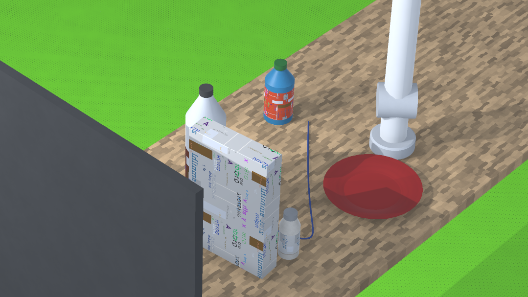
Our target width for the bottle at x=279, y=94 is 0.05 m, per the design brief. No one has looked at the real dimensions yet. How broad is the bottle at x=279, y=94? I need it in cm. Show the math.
Depth ~ 390.4 cm
Endpoints: (264, 91), (293, 92)
Size in pixels = sqrt((293 - 264)**2 + (92 - 91)**2) = 29 px
Focal length ~ 1680 px
True size = depth * size in pixels / focal length = 390.4 * 29 / 1680 = 6.7 cm
